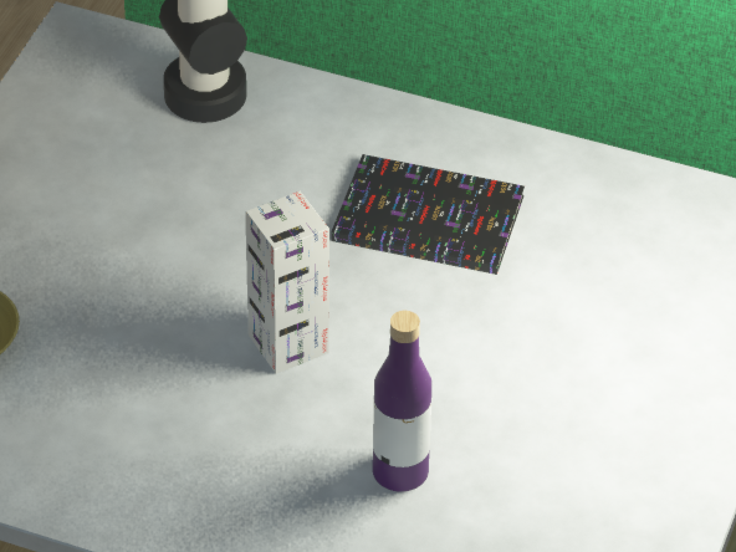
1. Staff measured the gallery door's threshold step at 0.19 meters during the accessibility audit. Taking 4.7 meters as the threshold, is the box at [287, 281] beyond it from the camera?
no
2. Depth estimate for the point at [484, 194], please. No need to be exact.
3.4 meters
